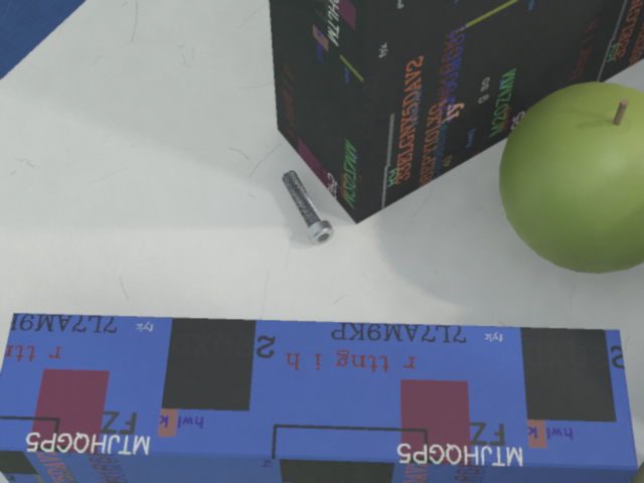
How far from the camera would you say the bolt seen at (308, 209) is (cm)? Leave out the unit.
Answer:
37.3
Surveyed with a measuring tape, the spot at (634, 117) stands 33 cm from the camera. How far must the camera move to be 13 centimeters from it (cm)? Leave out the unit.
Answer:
20
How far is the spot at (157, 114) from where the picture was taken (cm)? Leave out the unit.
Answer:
40.9
